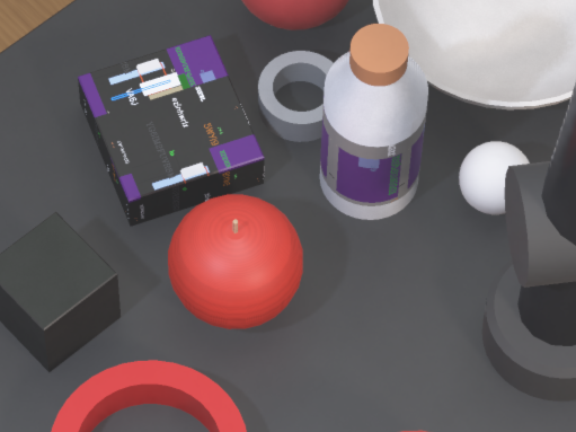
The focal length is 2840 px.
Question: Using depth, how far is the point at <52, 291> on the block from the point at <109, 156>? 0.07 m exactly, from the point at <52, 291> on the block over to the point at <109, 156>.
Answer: The answer is 0.07 m.

